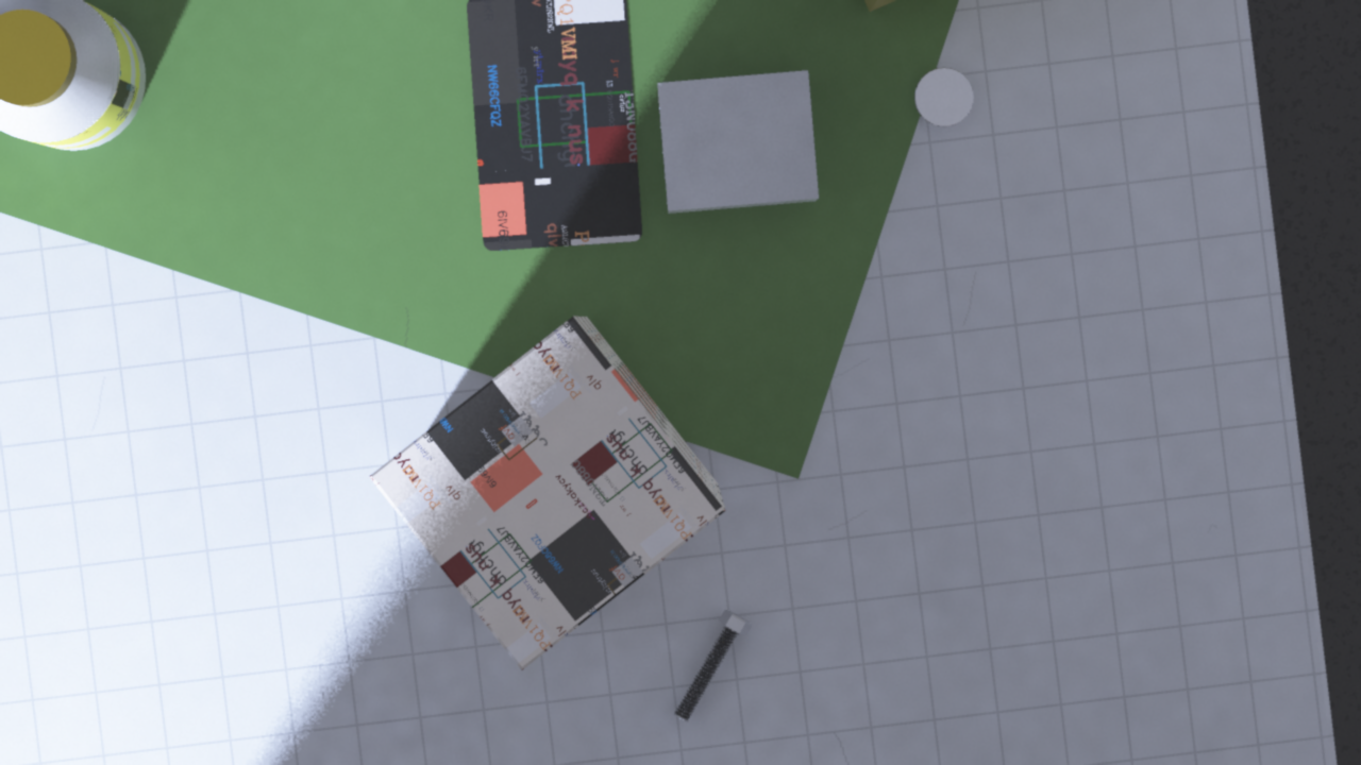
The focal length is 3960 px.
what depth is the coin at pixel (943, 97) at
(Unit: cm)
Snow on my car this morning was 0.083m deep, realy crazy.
134 cm
